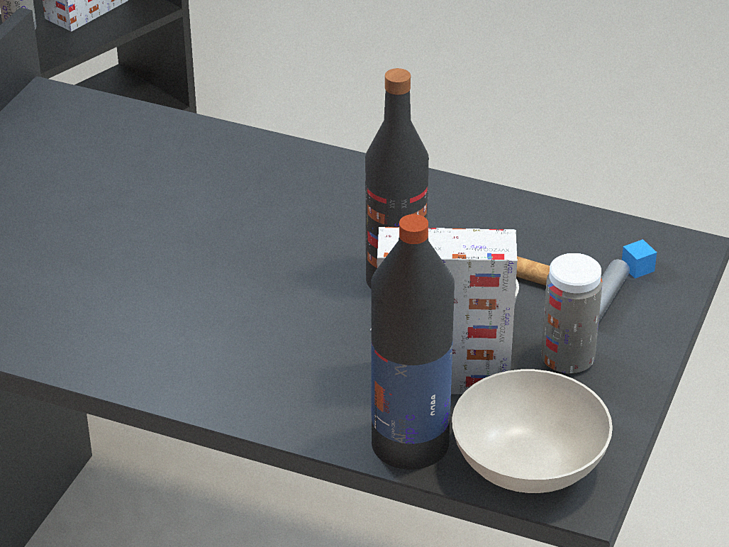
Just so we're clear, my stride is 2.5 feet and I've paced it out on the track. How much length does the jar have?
0.5 feet.
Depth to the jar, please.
6.9 feet.
